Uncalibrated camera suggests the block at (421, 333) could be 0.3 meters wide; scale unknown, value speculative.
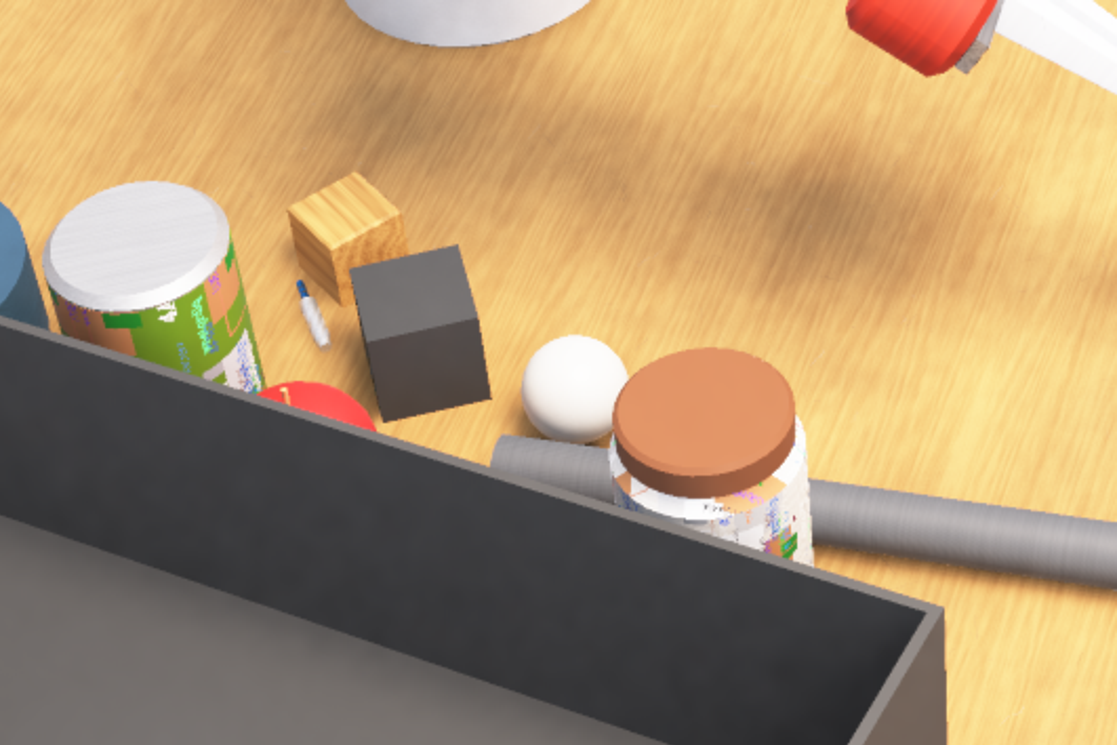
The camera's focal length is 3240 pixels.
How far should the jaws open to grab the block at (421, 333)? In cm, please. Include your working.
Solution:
Depth ~ 128.5 cm
Edge pixels: (364, 346), (479, 320)
Apparent size = sqrt((479 - 364)**2 + (346 - 320)**2) = 118 px
Real size = depth * apparent size / focal length = 128.5 * 118 / 3240 = 4.7 cm
